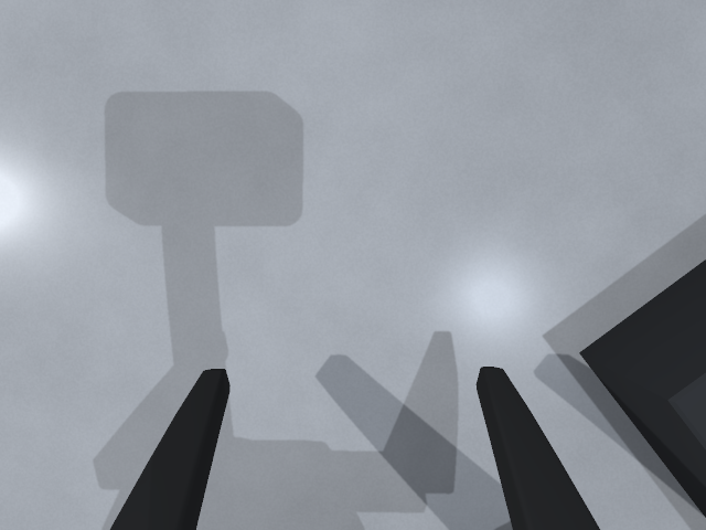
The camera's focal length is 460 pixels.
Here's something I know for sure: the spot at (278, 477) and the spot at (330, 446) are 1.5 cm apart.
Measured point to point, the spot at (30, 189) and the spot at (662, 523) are 17.2 cm apart.
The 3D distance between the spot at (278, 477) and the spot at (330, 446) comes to 1.5 cm.
